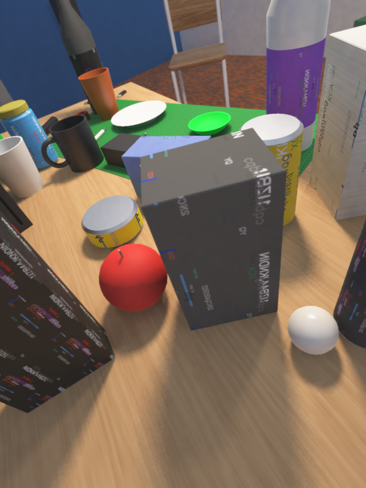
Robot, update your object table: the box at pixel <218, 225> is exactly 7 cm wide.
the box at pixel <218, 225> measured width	7 cm
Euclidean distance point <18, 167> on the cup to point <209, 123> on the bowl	31 cm
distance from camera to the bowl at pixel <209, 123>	47 cm
